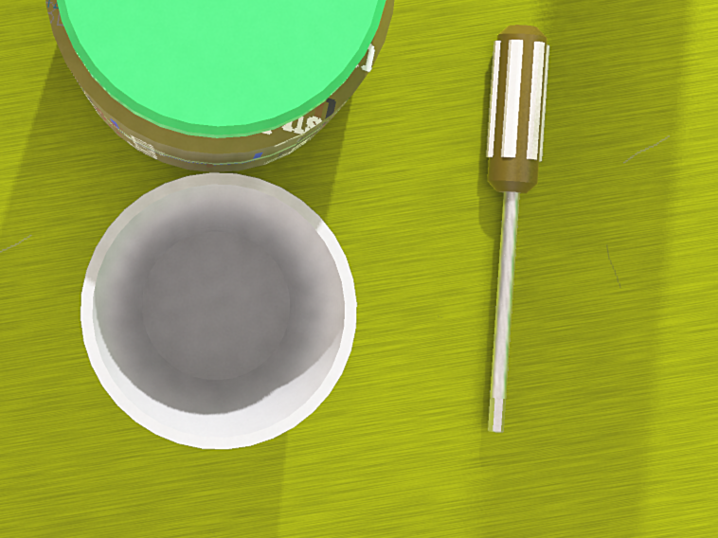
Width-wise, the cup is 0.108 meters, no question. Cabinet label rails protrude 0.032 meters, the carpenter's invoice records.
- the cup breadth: 0.108 meters.
